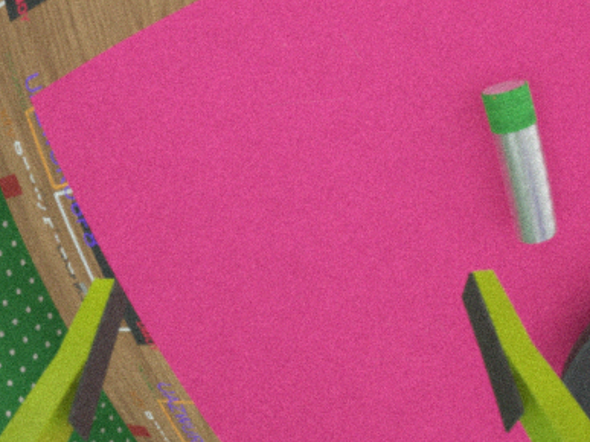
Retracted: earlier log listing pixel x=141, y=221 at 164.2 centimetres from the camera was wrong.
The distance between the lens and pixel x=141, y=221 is 25.4 centimetres.
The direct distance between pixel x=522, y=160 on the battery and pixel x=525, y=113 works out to 2 centimetres.
